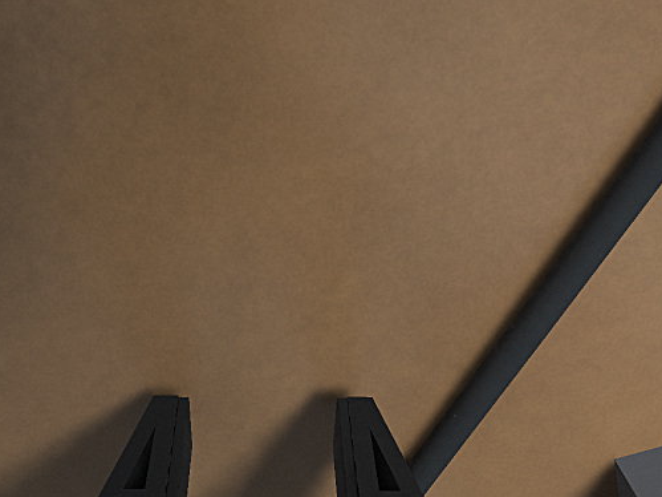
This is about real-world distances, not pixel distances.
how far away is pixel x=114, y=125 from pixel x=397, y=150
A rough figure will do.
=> Roughly 4 centimetres.
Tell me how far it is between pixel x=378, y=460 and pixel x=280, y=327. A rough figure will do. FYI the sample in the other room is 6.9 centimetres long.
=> Roughly 3 centimetres.
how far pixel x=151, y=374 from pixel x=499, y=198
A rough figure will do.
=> Roughly 6 centimetres.
